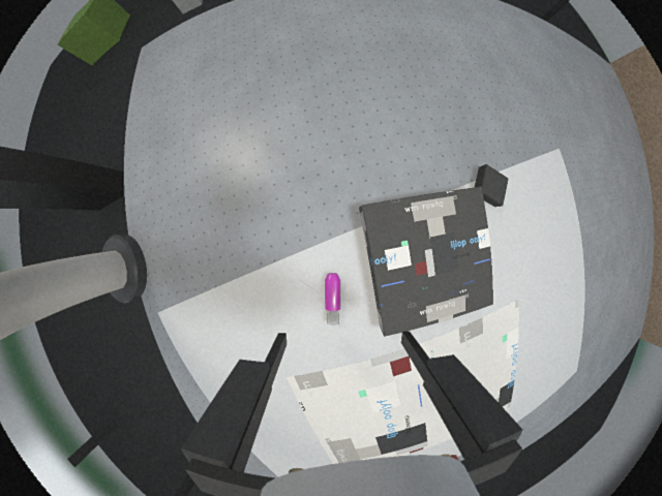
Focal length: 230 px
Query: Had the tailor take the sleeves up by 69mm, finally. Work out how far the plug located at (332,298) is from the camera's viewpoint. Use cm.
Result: 21.1
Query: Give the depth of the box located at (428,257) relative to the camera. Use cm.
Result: 19.3
